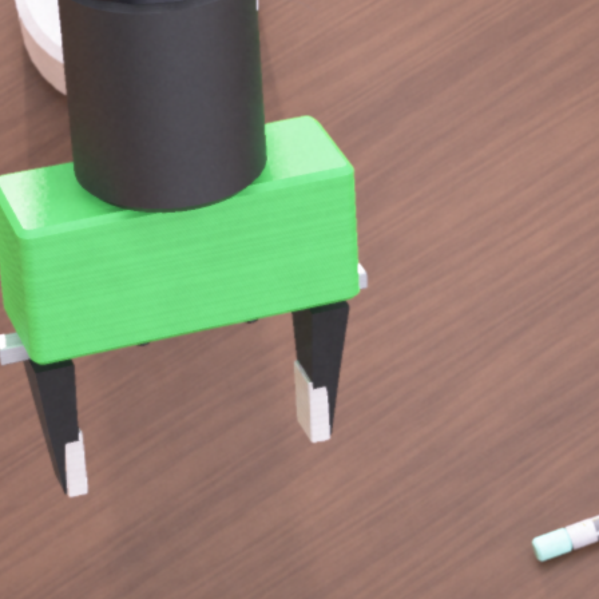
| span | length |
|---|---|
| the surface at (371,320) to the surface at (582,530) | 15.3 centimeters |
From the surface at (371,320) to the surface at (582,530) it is 15.3 centimeters.
